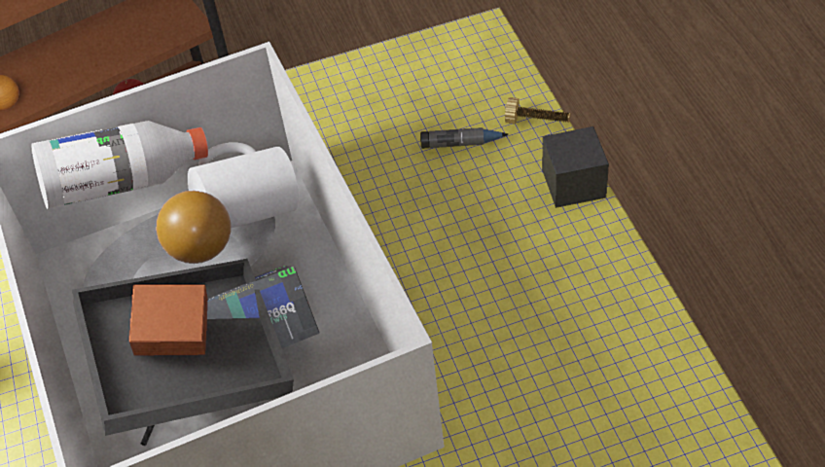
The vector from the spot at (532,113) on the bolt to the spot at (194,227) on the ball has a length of 435 mm.
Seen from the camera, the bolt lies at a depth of 1308 mm.
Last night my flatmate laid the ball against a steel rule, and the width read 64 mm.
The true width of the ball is 64 mm.
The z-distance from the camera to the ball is 1047 mm.
